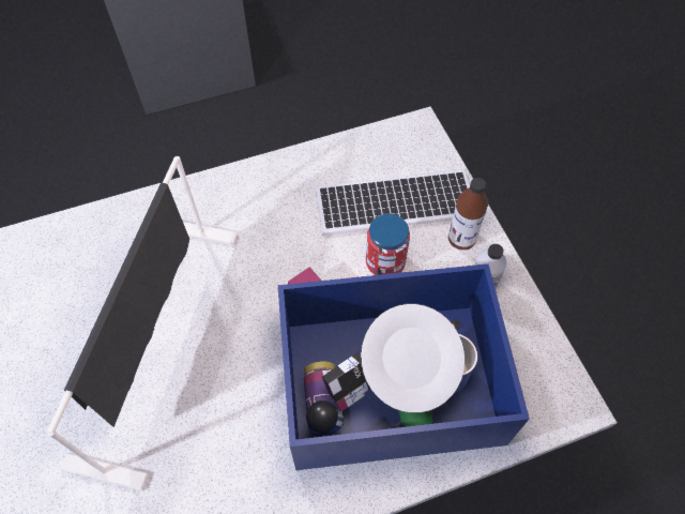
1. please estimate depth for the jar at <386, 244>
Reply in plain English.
Its depth is about 131 cm.
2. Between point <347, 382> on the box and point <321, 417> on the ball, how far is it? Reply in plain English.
Close to 7.8 cm.
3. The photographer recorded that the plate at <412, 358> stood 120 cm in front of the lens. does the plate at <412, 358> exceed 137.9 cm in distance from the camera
No
